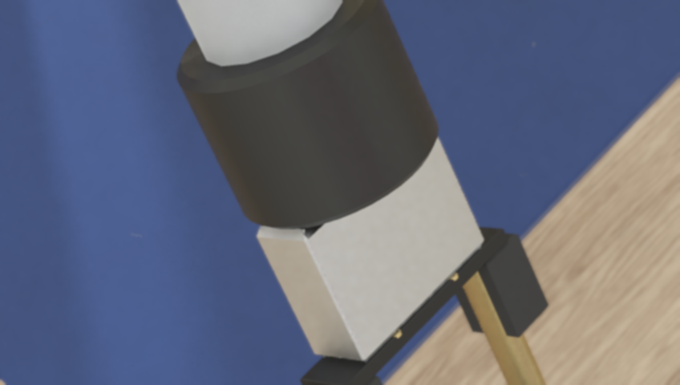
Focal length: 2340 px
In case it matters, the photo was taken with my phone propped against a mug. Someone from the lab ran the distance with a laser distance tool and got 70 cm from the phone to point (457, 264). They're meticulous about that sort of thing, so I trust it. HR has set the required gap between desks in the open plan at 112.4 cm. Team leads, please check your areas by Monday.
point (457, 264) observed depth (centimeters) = 70
